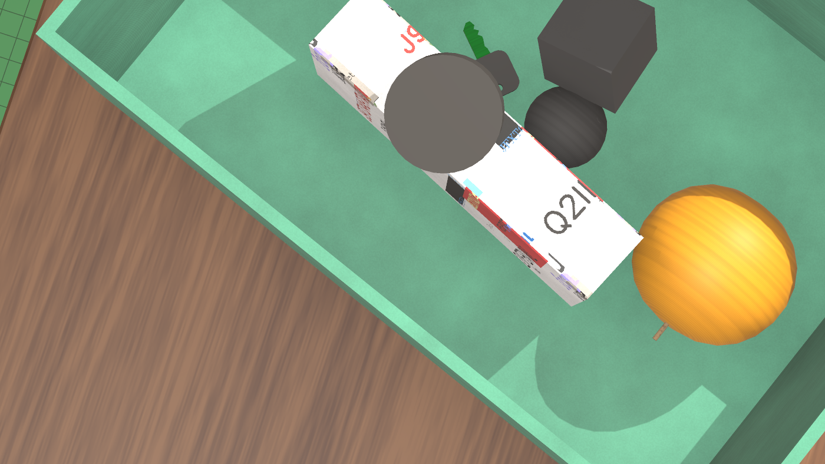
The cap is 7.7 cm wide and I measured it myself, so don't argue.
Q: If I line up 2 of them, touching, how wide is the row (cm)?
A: 15.4
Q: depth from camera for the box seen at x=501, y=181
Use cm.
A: 126.2
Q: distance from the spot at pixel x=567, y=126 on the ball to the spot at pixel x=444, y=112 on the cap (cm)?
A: 13.7
